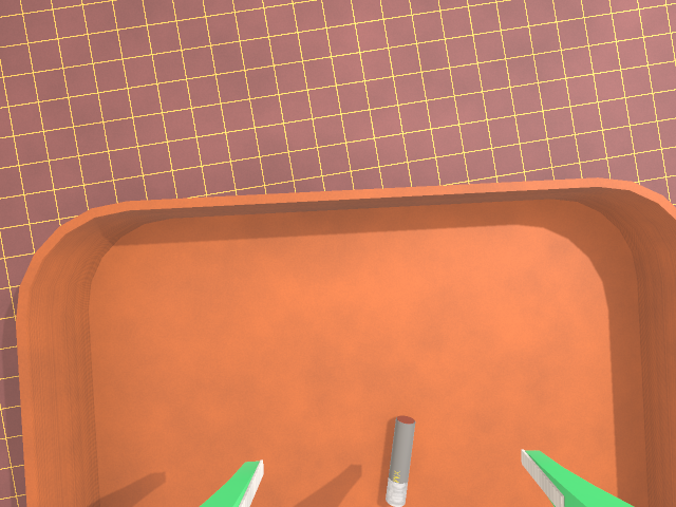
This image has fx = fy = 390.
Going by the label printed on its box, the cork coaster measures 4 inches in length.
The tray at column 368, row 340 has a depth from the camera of 8 inches.
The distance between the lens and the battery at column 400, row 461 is 8 inches.
